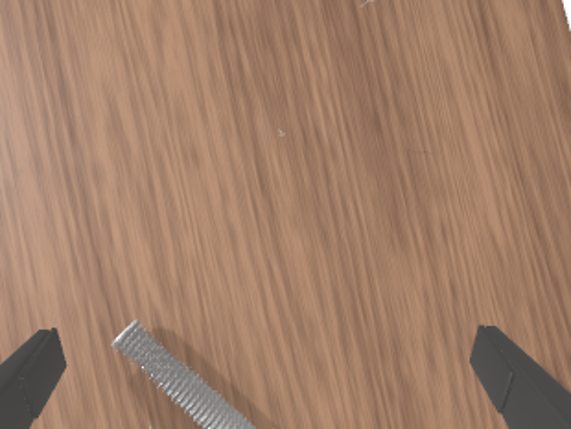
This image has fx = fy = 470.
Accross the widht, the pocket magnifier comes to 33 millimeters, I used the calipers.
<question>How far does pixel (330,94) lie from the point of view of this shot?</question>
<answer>151 millimeters</answer>
